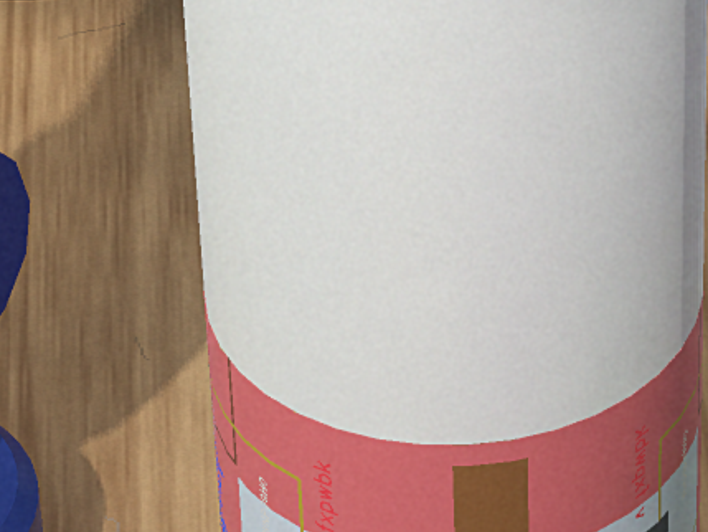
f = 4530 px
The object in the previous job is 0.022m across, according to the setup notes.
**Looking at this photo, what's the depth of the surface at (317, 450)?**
0.774m

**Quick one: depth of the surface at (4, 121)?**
1.098m

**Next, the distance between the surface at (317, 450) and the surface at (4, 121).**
0.34m

